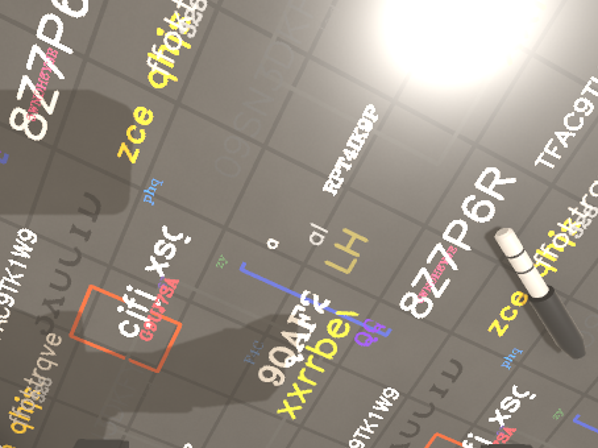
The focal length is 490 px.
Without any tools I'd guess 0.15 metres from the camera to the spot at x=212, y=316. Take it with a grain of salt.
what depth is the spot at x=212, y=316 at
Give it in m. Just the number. 0.186
